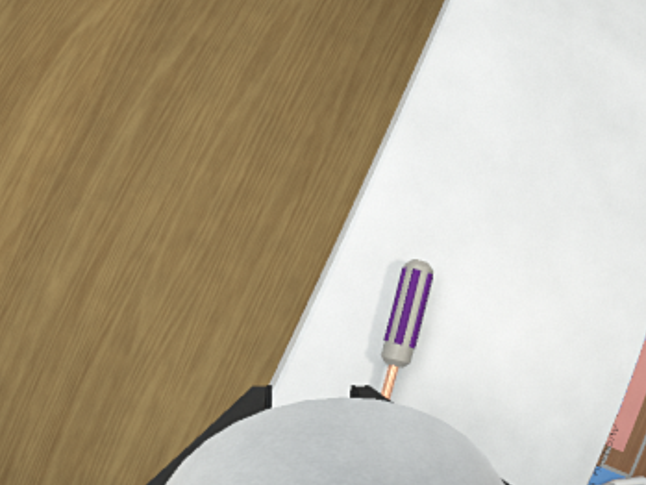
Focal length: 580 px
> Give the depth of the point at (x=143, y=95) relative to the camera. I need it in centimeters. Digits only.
112.2
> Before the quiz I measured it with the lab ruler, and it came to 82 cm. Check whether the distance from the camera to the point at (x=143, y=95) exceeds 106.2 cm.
no
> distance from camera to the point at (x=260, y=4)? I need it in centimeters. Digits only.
86.3
